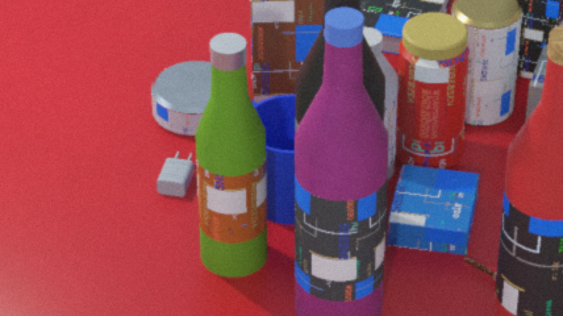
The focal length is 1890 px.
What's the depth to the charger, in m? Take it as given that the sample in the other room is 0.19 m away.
The camera is 1.76 m from the charger.
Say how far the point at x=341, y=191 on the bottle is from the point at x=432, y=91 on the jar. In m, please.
Looks like 0.24 m.
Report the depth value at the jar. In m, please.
1.72 m, roughly.
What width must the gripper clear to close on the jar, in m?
0.06 m, roughly.
